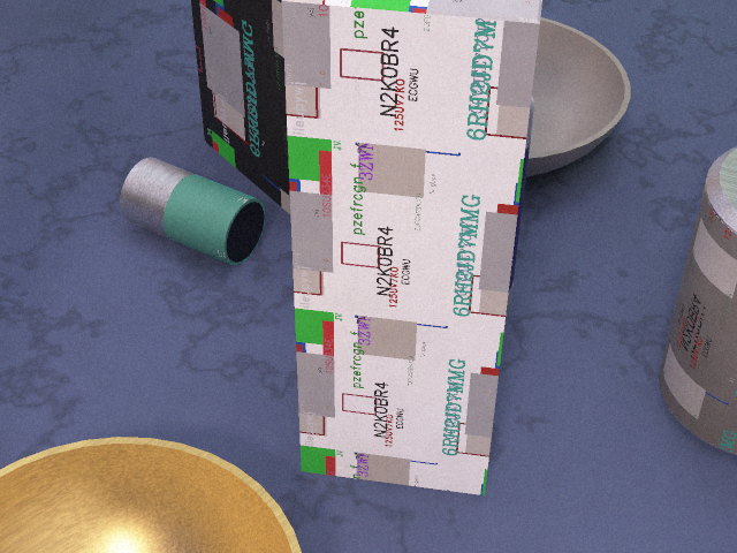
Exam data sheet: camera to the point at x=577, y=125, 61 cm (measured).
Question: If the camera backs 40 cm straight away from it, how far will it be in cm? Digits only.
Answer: 101

